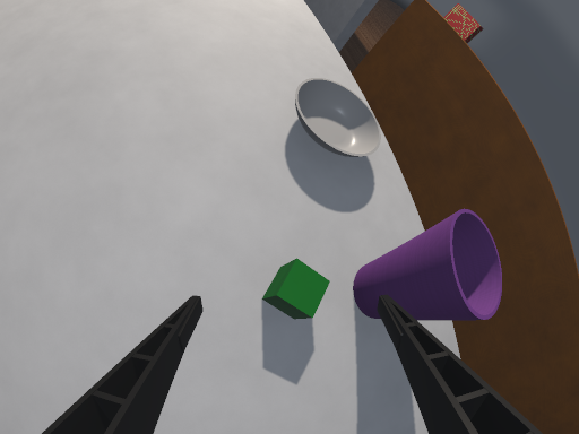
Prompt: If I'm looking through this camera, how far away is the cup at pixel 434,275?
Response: 15 cm

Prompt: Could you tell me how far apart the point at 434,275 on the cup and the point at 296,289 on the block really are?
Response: 9.2 cm

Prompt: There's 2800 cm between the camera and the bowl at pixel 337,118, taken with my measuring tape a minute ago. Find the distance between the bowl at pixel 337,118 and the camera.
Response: That 2800 cm doesn't fit this picture. I'd estimate 31.2 cm.

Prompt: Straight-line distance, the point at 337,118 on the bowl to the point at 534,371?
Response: 67.5 cm

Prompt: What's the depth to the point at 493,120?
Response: 43.3 cm

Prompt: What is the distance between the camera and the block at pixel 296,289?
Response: 18.4 cm

